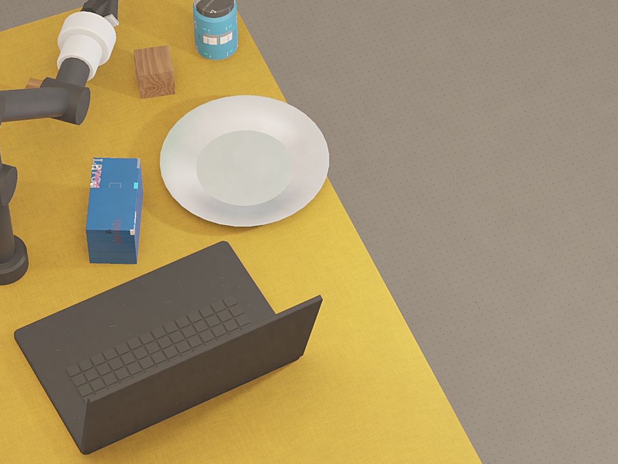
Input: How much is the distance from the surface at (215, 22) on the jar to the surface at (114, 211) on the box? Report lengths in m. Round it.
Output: approx. 0.4 meters
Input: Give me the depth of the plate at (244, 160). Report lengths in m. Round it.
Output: approx. 3.7 meters
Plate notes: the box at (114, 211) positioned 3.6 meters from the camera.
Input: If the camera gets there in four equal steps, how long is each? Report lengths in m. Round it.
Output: 0.9 meters
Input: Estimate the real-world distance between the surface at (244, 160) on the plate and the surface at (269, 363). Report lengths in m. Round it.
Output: approx. 0.4 meters
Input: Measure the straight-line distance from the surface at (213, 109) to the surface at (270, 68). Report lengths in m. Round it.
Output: approx. 1.1 meters
